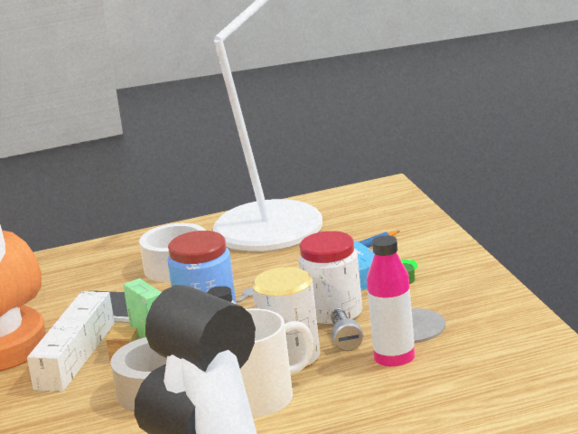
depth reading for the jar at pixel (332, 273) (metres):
2
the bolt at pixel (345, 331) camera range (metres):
1.95
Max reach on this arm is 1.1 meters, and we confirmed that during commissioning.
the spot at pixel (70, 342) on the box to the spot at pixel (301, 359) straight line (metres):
0.3
